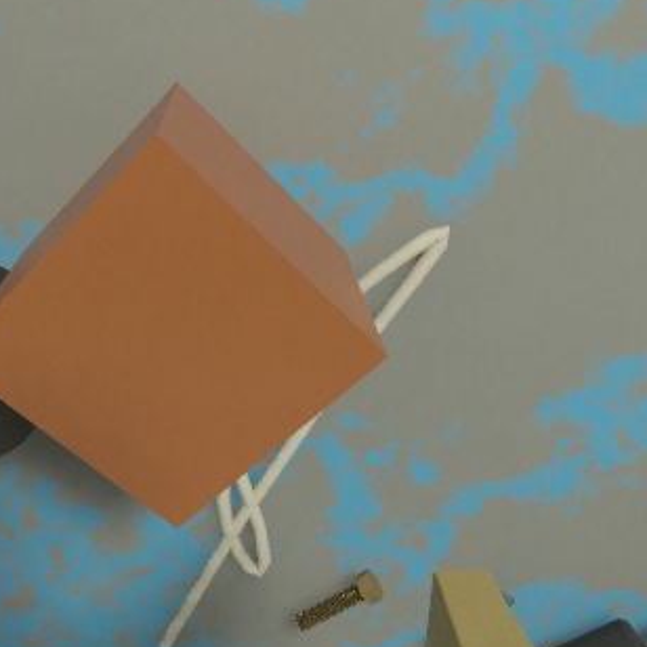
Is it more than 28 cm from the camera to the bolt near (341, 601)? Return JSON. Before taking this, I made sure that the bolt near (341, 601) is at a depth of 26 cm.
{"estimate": false}

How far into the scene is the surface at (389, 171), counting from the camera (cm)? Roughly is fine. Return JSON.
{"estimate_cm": 20}

